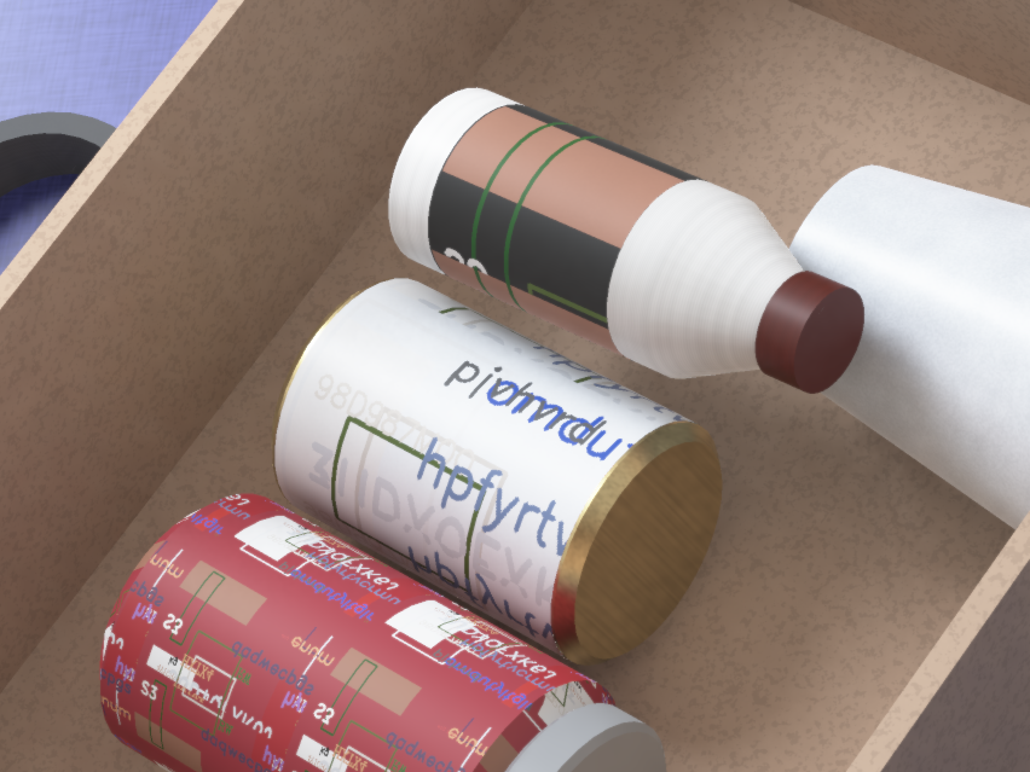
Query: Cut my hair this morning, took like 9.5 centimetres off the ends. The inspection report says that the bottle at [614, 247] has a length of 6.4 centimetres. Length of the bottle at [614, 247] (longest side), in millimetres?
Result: 64 mm
